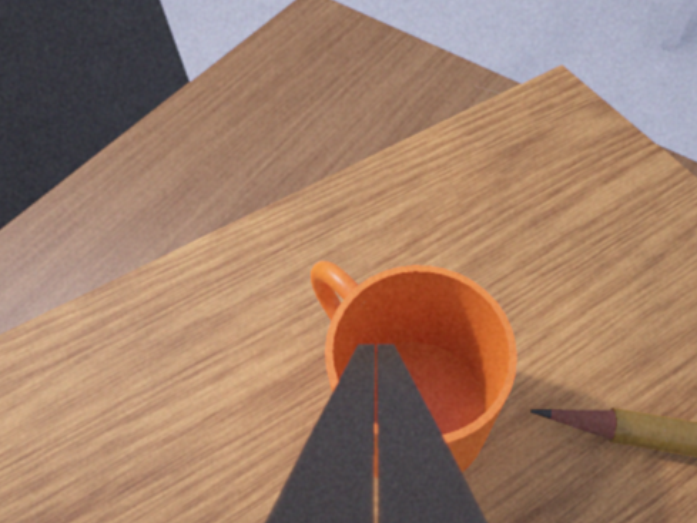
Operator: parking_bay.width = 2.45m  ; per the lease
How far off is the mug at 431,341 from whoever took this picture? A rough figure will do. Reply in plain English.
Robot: The z-distance from the camera to the mug at 431,341 is 0.33m.
